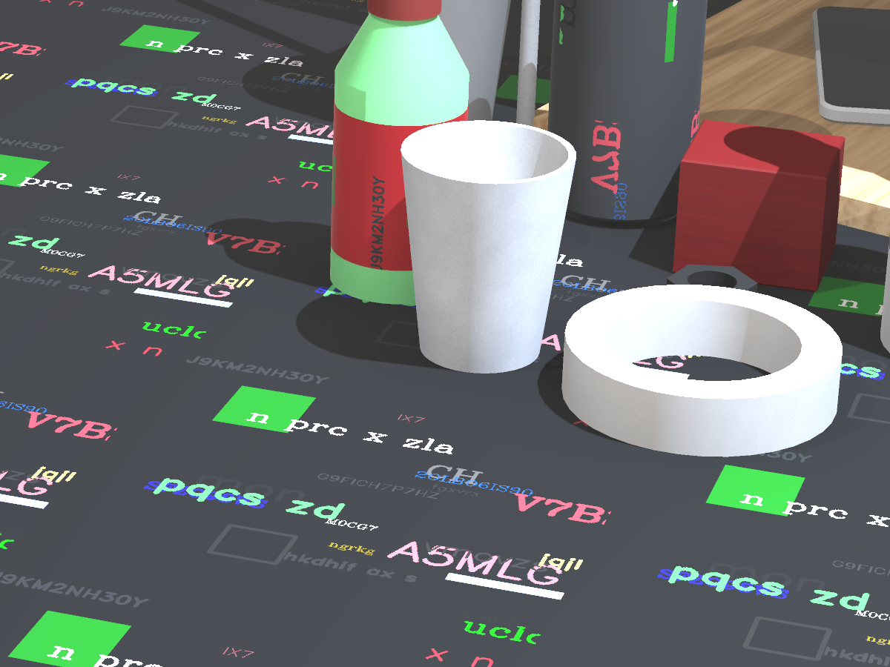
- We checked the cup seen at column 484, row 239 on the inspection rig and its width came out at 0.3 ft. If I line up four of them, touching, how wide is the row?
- That comes to 1.2 ft.
